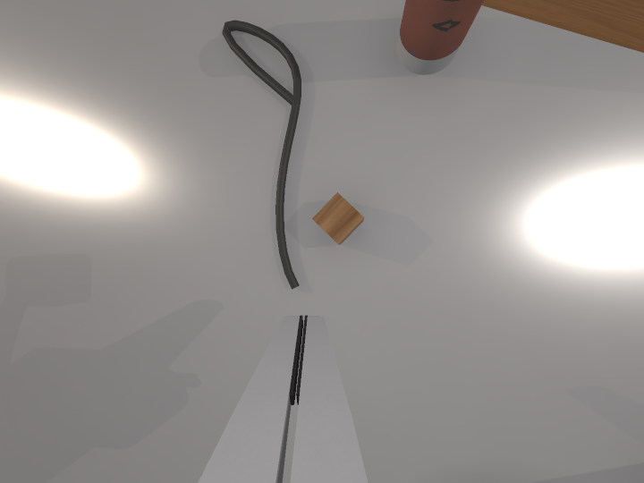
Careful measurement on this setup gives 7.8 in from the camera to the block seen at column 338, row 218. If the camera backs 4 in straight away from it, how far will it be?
11.8 in
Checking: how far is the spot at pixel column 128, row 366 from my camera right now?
10.1 in
